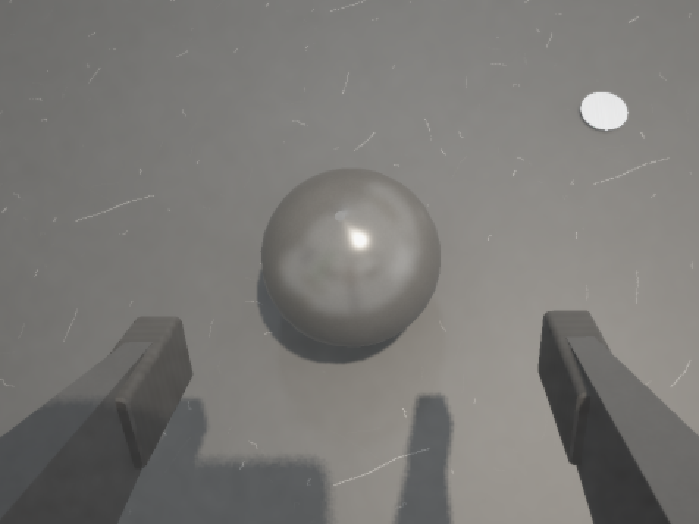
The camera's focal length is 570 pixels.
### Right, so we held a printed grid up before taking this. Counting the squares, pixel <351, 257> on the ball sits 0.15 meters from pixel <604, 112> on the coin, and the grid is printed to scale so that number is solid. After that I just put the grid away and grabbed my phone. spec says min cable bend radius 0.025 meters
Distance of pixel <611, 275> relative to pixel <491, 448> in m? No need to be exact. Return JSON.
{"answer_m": 0.08}

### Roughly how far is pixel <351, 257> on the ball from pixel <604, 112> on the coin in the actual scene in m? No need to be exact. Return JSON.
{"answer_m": 0.15}

